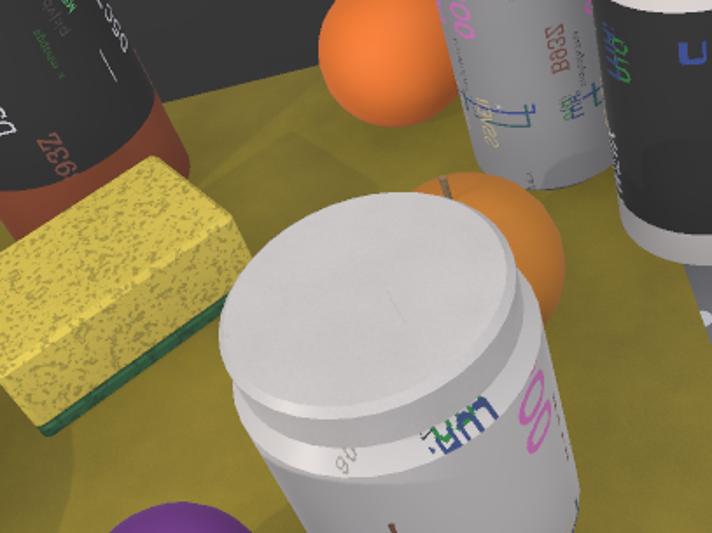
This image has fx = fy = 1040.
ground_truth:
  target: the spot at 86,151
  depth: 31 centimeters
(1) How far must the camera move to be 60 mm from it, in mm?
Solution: 250 mm.
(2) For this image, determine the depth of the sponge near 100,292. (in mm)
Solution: 272 mm.
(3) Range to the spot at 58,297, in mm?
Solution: 276 mm.
